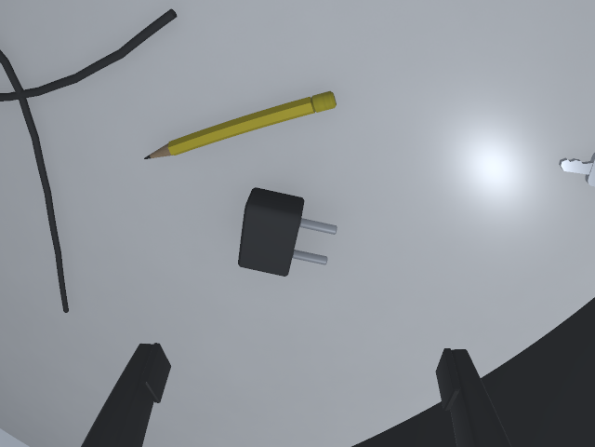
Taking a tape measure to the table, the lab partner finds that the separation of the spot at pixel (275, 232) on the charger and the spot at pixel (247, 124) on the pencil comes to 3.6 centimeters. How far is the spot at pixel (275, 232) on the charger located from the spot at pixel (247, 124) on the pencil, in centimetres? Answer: The segment joining the spot at pixel (275, 232) on the charger and the spot at pixel (247, 124) on the pencil has a length of 3.6 centimeters.
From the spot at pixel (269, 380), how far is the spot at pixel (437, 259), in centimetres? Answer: From the spot at pixel (269, 380) to the spot at pixel (437, 259) it is 11.8 centimeters.
